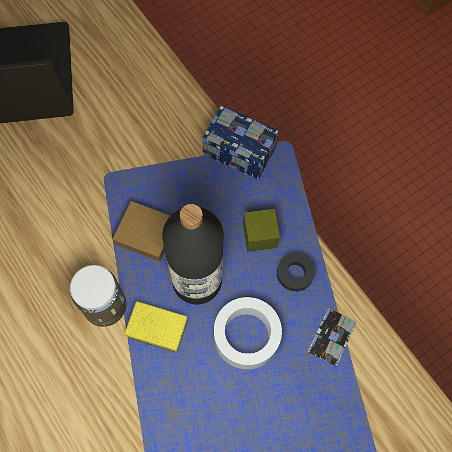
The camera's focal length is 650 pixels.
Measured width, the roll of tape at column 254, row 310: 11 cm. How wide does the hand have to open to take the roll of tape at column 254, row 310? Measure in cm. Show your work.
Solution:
Actual size = 11.0 cm (your figure)
So the width is 11.0 cm.
